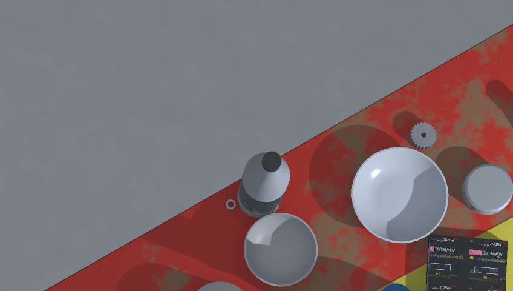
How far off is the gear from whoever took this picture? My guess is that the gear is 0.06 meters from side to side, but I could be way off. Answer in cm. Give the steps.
Physical span ~ 4.6 cm
Opposite edges: (412, 128), (433, 144)
Span in pixels = sqrt((433 - 412)**2 + (144 - 128)**2) = 26 px
Focal length ~ 1750 px
Depth = focal length * physical span / span in pixels = 1750 * 4.6 / 26 = 309.6 cm
